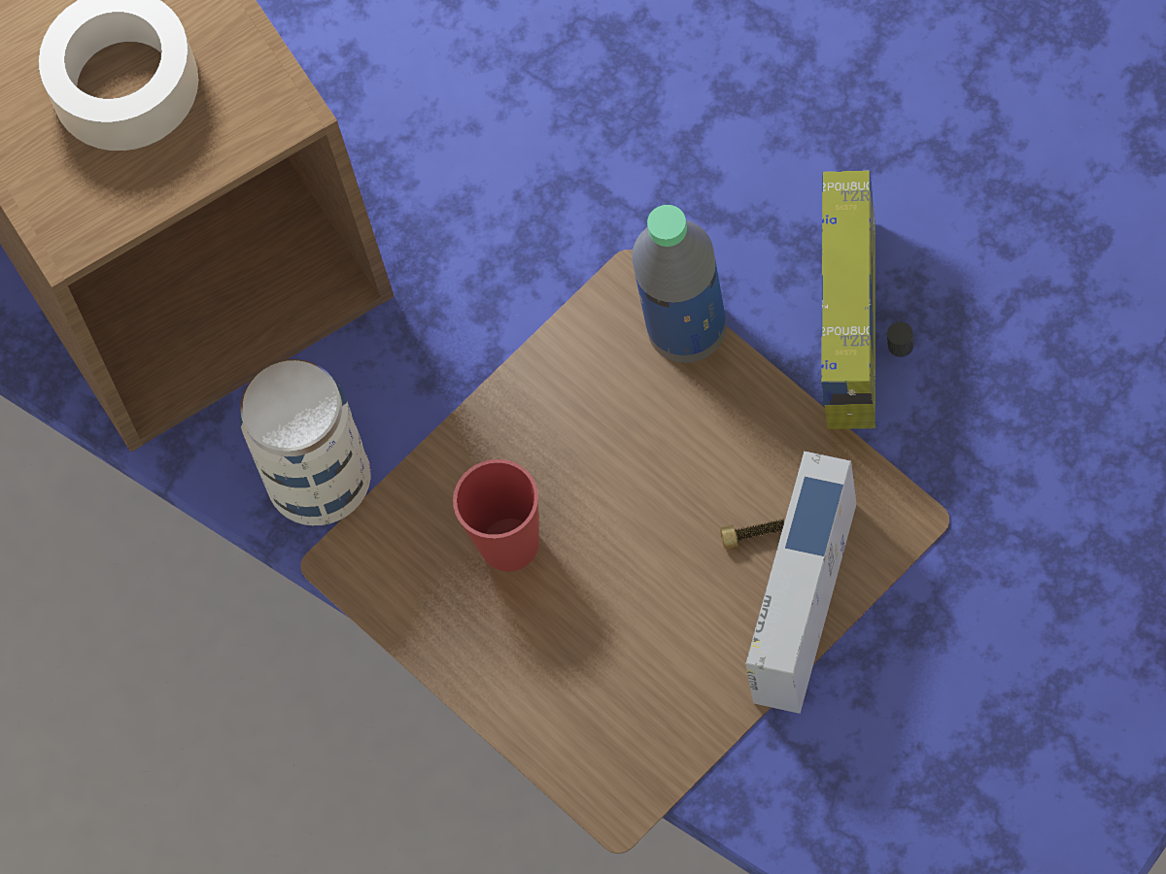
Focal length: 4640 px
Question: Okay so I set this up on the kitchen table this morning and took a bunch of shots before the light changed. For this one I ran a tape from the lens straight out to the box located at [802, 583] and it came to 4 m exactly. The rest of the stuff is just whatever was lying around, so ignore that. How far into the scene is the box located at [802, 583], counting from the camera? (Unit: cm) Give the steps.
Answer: Distance from the camera ≈ 400.0 cm (from the question)
Answer: 400.0 cm
